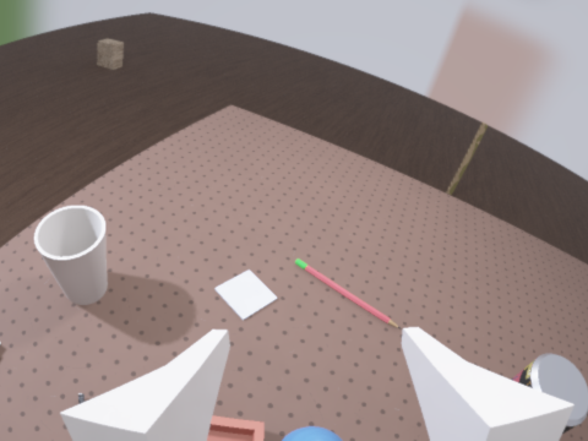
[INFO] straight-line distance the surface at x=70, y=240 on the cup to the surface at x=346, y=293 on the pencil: 30.3 cm
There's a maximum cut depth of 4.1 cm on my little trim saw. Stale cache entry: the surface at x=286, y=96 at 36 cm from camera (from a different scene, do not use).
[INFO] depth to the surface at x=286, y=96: 280.7 cm
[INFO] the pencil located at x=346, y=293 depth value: 39.2 cm
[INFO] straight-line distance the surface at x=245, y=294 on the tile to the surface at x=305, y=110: 245.8 cm
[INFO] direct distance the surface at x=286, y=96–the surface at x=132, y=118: 129.1 cm
